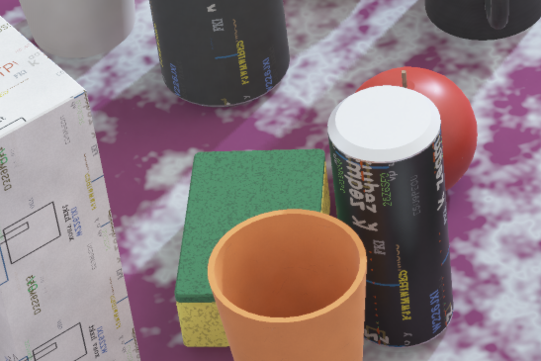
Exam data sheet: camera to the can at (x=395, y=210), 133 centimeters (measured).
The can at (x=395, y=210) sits 133 centimeters from the camera.
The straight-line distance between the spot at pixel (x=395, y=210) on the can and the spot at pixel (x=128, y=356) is 18 centimeters.
